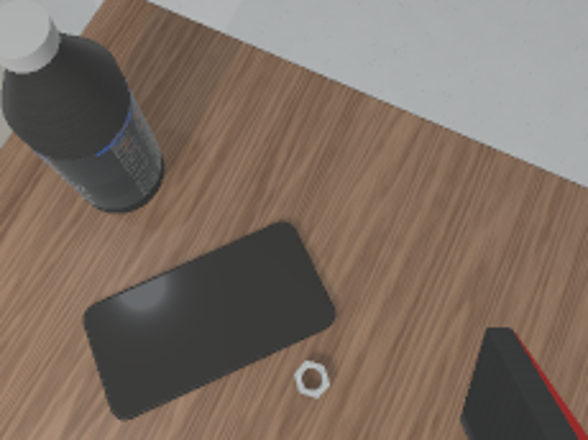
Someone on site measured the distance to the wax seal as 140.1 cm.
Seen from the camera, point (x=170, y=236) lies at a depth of 41.8 cm.
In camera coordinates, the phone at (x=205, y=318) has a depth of 39.8 cm.
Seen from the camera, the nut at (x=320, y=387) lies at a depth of 39.1 cm.
